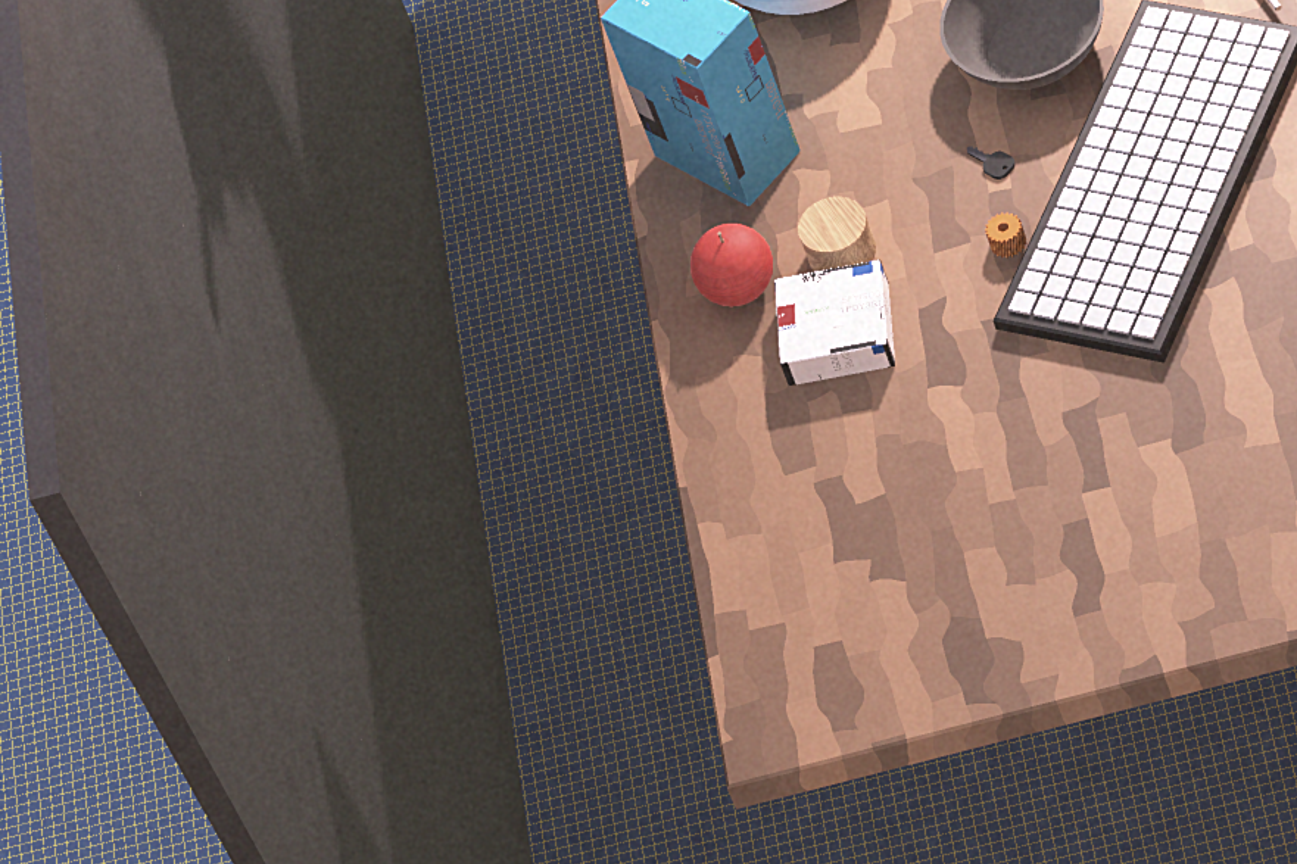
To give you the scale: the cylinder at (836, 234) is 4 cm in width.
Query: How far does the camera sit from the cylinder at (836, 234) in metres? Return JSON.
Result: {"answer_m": 3.59}
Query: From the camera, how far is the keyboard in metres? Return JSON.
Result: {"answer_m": 3.59}
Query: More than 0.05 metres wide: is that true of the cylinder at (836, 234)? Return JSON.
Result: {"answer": false}
